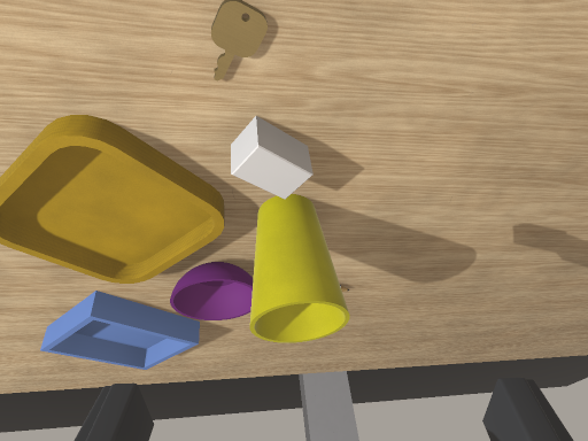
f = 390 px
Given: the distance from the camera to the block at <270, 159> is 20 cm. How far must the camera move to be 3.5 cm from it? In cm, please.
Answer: 16.5 cm.
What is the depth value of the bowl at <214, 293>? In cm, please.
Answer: 34.2 cm.
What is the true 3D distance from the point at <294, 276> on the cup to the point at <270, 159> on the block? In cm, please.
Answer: 6.5 cm.
